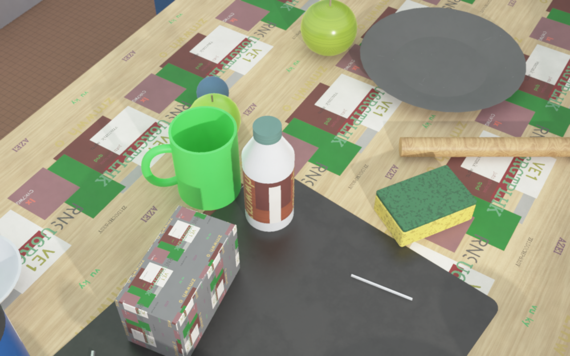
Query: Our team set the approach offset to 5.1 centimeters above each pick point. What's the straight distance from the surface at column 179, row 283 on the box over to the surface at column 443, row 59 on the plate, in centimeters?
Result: 53.8cm
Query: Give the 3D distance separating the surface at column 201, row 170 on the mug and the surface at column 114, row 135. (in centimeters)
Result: 19.1cm
